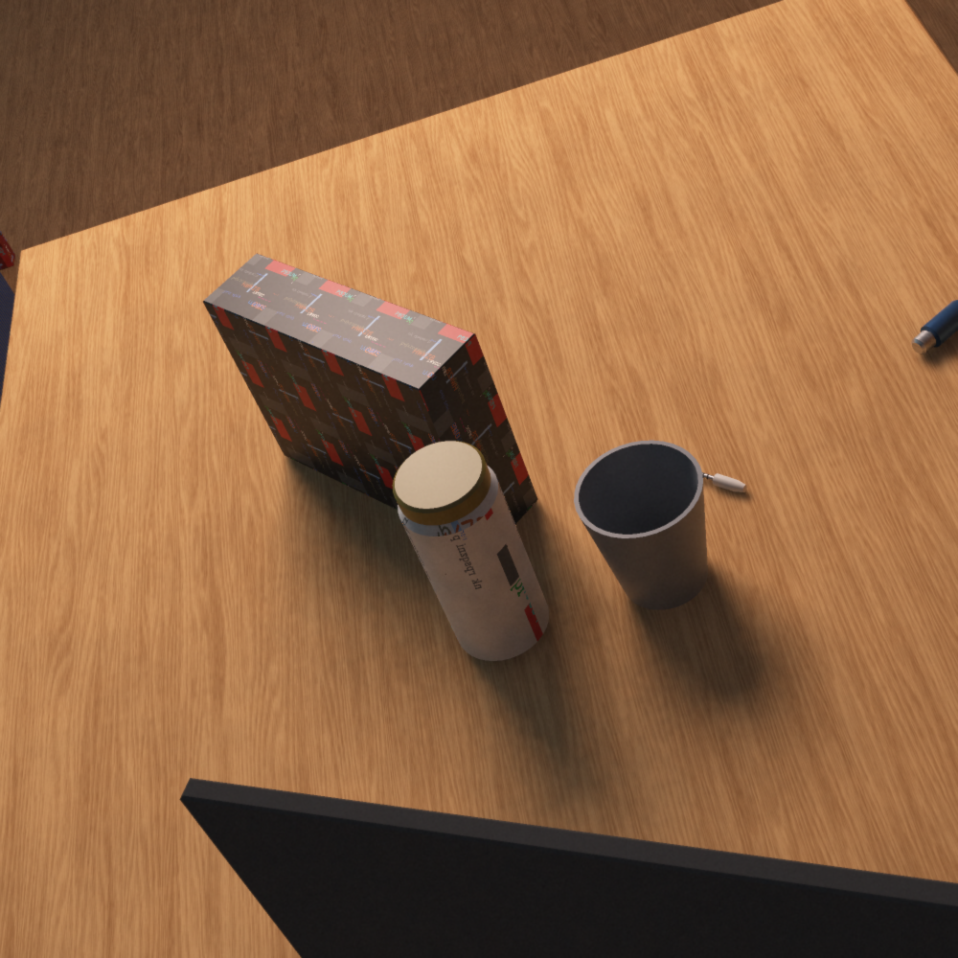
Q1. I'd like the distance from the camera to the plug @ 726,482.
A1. approximately 1.066m

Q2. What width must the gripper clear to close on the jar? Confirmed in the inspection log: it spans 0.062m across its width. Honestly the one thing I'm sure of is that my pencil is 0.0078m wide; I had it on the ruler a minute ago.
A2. 0.062m

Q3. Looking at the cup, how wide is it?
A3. approximately 0.074m

